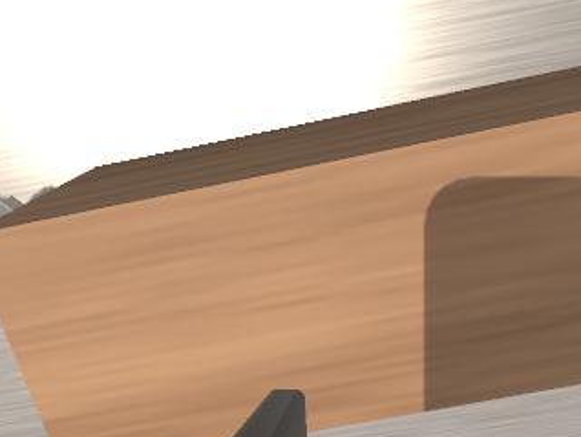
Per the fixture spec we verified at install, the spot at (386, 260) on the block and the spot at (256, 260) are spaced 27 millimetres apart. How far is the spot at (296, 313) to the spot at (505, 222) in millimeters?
48
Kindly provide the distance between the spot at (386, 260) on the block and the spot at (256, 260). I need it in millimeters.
27
